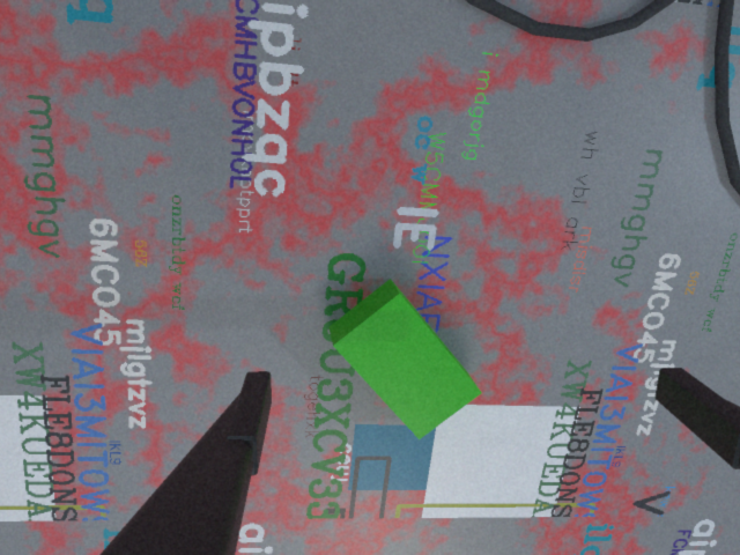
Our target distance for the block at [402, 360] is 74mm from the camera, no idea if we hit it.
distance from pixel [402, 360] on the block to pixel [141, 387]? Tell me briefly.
About 74mm apart.
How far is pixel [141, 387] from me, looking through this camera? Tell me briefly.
Roughly 157mm.
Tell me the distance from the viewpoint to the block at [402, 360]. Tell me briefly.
Somewhere near 153mm.
